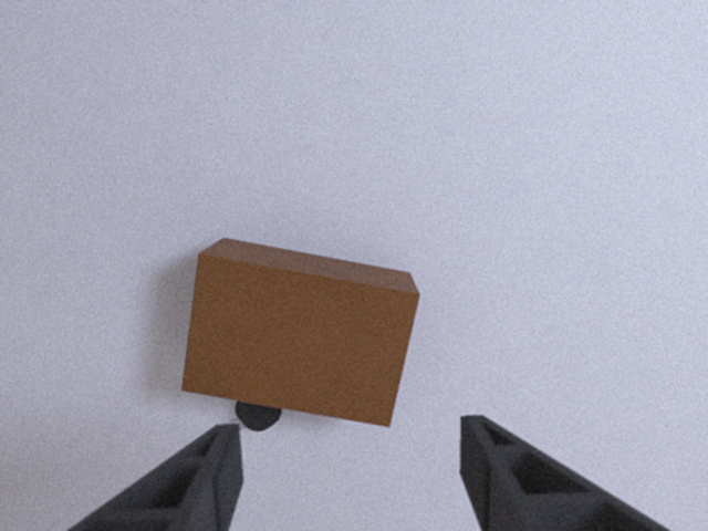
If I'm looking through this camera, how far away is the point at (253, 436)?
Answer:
about 28.4 centimetres
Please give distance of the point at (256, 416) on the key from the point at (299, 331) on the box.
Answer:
about 8.2 centimetres
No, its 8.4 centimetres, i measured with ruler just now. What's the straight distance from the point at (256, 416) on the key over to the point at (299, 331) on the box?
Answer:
8.4 centimetres
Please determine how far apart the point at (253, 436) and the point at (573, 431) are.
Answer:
about 18.6 centimetres
